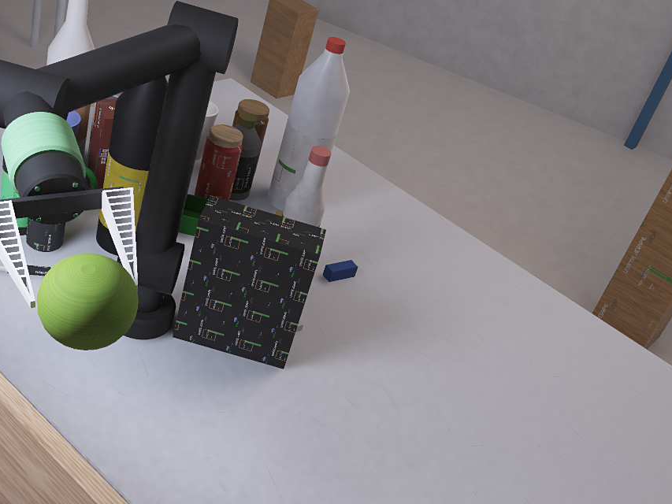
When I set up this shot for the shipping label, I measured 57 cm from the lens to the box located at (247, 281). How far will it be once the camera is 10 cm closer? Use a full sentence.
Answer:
That comes to 47 cm.
